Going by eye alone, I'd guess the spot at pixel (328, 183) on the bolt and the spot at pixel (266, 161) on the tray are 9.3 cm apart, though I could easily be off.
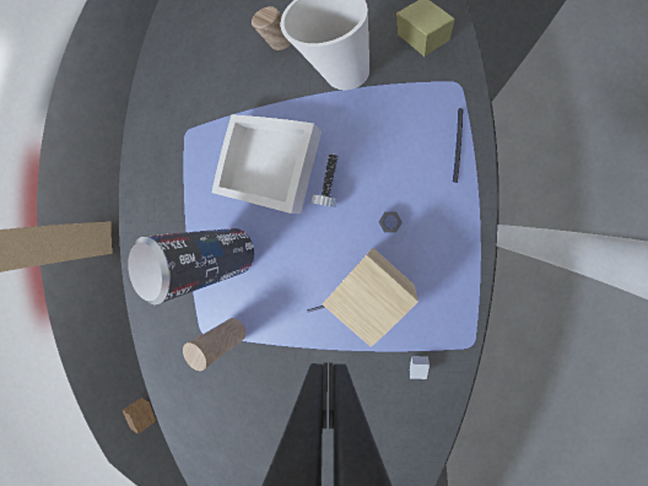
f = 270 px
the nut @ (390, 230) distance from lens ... 24.3 cm
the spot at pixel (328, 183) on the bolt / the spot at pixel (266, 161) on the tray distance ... 7.8 cm
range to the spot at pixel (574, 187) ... 42.6 cm
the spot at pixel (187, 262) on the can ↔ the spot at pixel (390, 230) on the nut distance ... 17.7 cm
